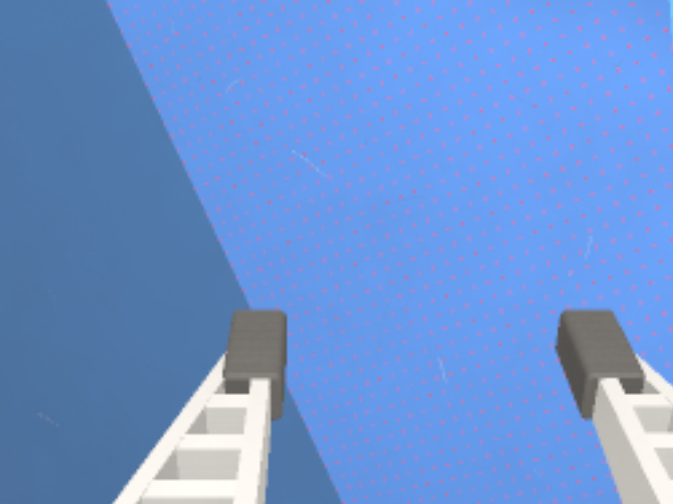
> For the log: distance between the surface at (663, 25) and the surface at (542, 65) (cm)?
5.6 cm
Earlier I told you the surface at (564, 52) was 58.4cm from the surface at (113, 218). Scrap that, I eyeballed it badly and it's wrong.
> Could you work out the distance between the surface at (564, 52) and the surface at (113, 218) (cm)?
29 cm
